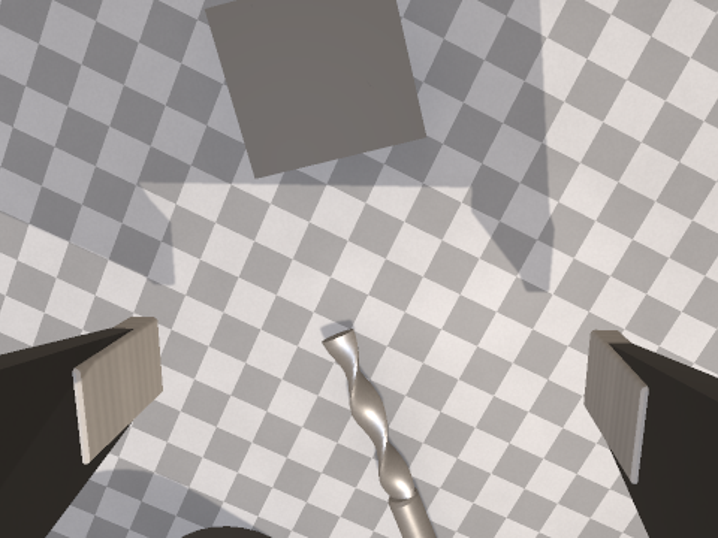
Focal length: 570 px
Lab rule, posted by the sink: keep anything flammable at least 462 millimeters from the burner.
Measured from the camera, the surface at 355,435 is 180 millimeters away.
